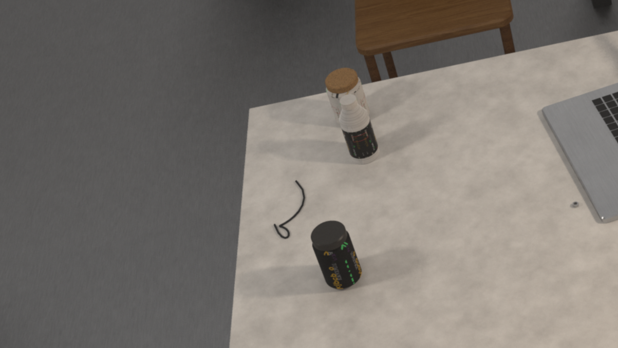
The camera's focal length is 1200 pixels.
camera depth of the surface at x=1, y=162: 4.23 m.
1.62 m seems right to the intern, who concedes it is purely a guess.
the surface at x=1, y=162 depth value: 4.23 m.
